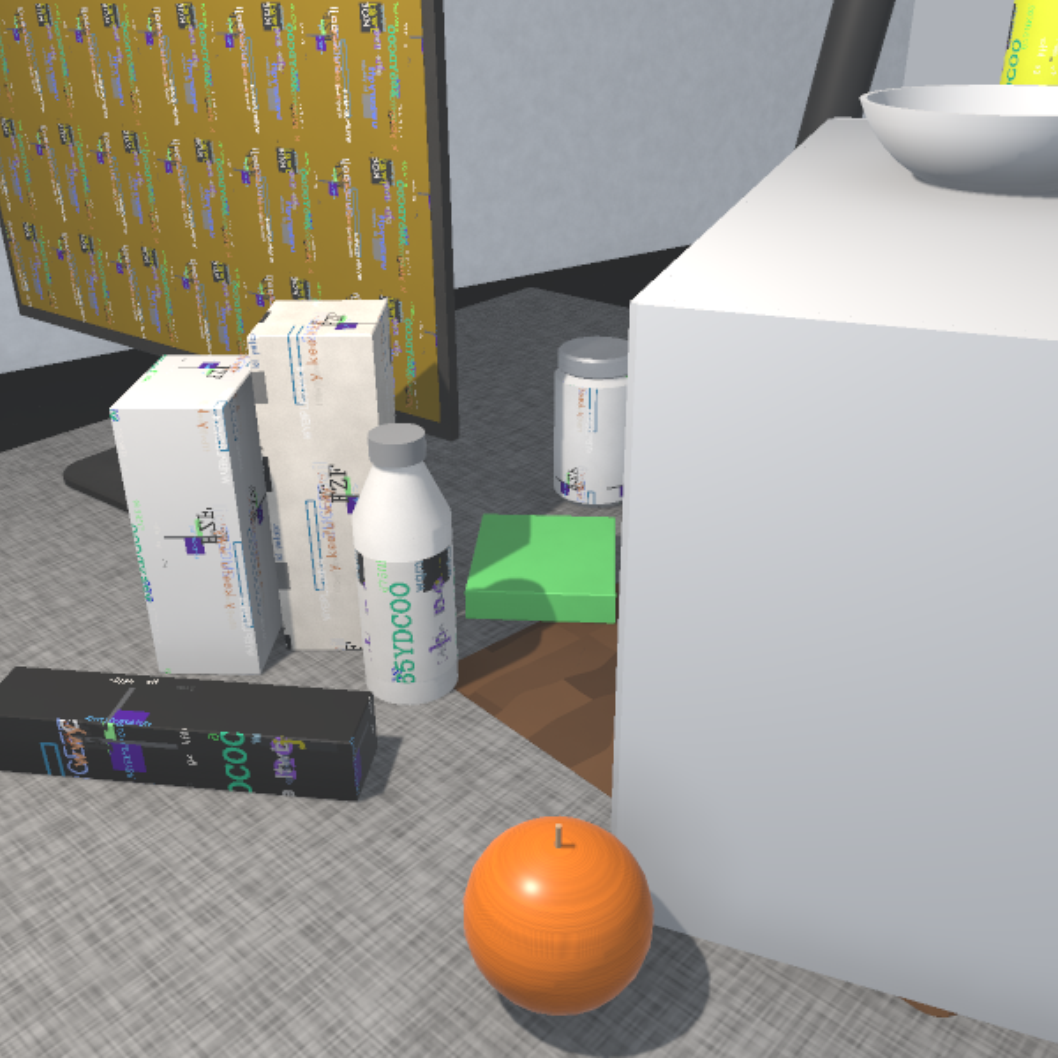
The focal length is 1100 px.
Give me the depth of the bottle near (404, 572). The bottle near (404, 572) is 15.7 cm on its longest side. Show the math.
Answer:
Real span = 15.7 cm (as stated)
Edges: (395, 423), (413, 705)
Span in the image = √((413 − 395)² + (705 − 423)²) = 283 px
Depth = focal length × real span / span in the image = 1100 × 15.7 / 283 = 61.0 cm
